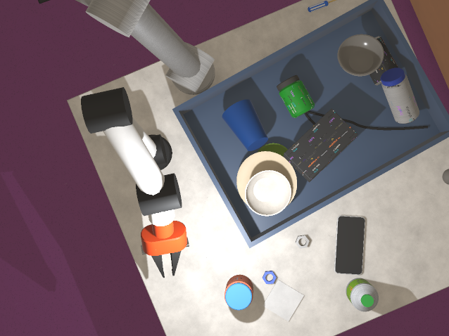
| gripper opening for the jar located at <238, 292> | 0.07 metres |
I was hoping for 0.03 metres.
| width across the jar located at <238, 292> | 0.07 metres |
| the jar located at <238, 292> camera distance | 1.83 metres |
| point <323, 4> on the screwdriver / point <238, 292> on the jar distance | 0.79 metres |
